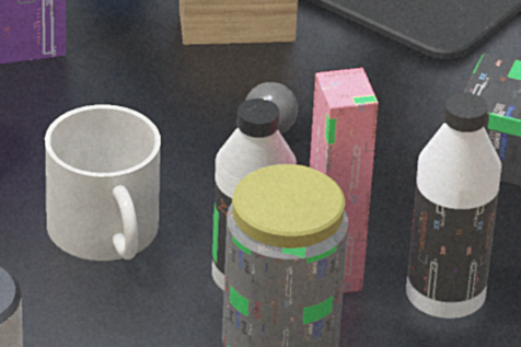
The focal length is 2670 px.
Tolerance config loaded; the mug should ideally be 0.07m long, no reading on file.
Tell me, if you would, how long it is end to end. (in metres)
It's 0.12m long.
